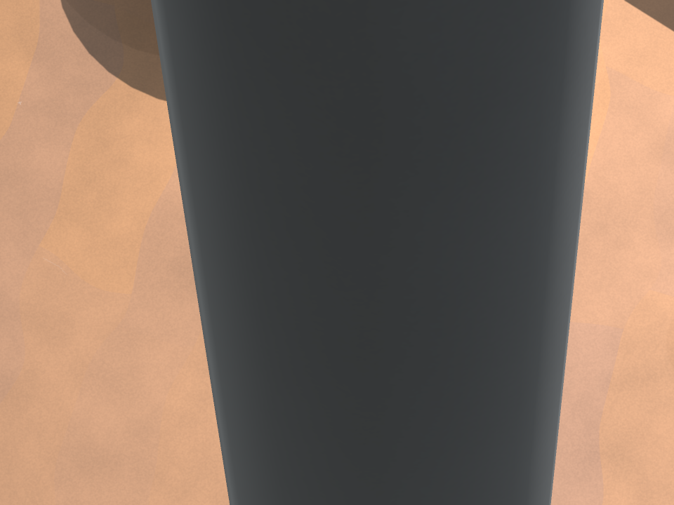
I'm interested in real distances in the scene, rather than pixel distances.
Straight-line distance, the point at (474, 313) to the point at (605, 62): 645 mm.
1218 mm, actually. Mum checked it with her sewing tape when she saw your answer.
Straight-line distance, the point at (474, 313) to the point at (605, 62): 1218 mm.
